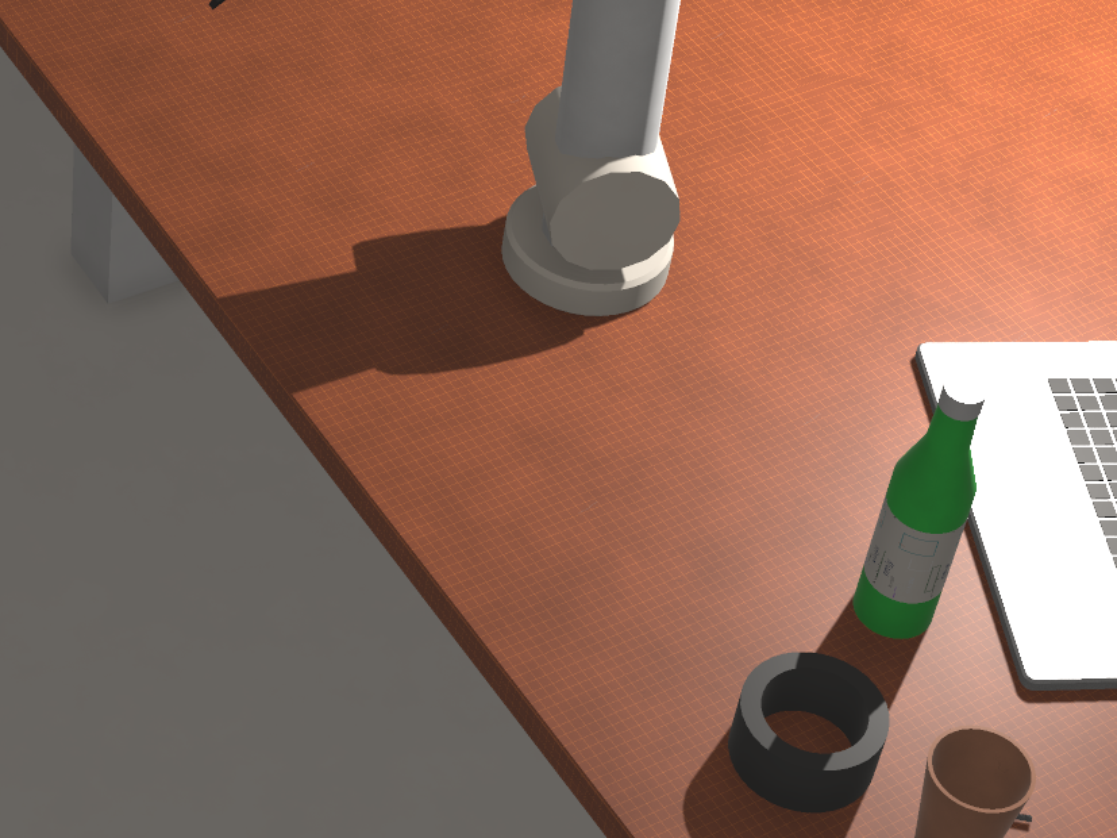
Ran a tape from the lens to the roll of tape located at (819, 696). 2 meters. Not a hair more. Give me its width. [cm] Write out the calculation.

Distance = 200.0 cm (your figure)
Opposite edges: (736, 712), (879, 752)
Size in the image = √((879 − 736)² + (752 − 712)²) = 148 px
Focal length ≈ 3000 px
Real size = distance × size in the image / focal length = 200.0 × 148 / 3000 = 9.9 cm
